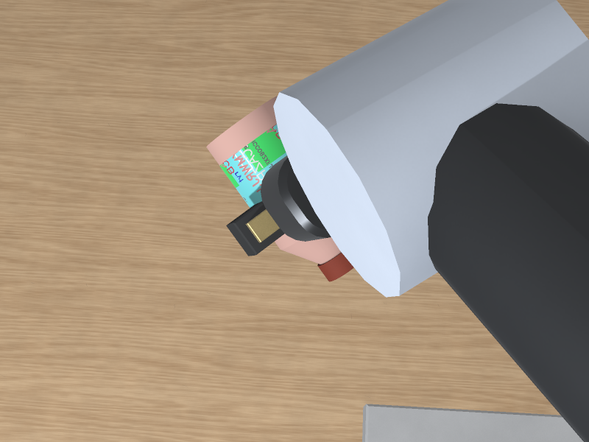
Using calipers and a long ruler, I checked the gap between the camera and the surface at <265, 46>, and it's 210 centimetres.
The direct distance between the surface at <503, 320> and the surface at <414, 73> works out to 11.1 centimetres.
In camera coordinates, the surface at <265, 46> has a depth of 210 centimetres.
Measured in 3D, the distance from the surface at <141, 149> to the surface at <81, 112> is 18.8 centimetres.
